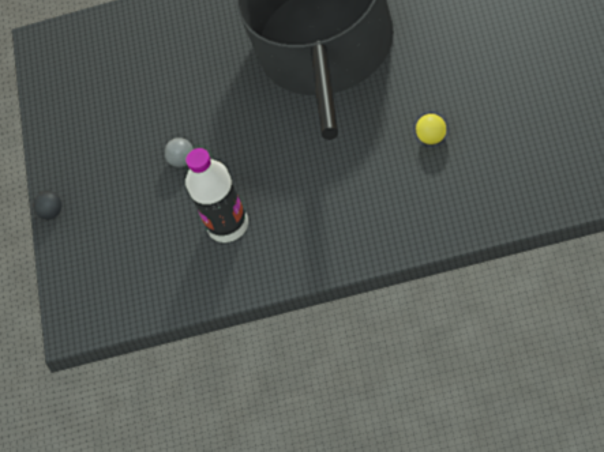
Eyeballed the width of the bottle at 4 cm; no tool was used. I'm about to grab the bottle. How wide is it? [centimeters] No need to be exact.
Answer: 5 cm
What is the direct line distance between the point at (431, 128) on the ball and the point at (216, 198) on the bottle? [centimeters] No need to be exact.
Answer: 30 cm
